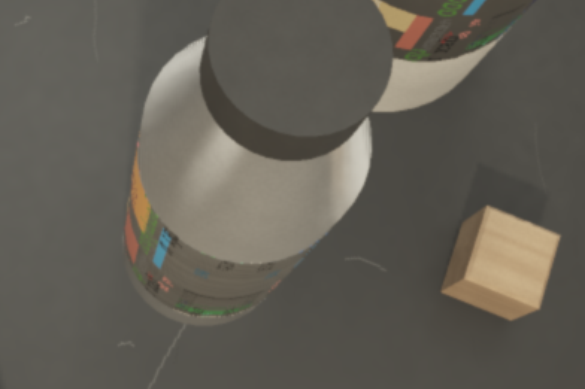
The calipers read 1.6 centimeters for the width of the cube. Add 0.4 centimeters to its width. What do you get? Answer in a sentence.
It works out to 2 centimeters.

